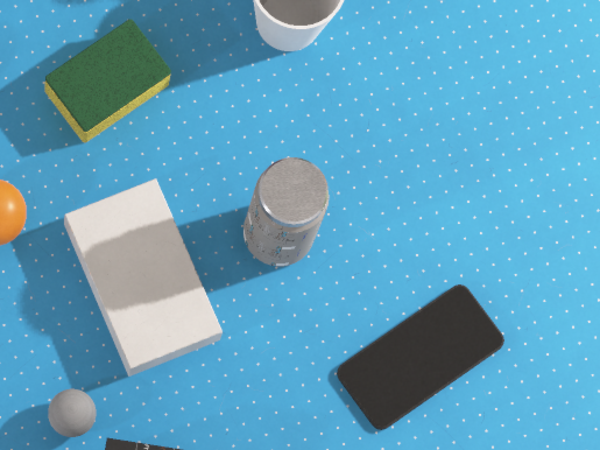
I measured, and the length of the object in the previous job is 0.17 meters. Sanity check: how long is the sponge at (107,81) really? 0.1 meters
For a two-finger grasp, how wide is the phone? 0.07 meters
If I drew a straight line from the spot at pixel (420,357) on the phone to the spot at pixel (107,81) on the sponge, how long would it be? 0.38 meters
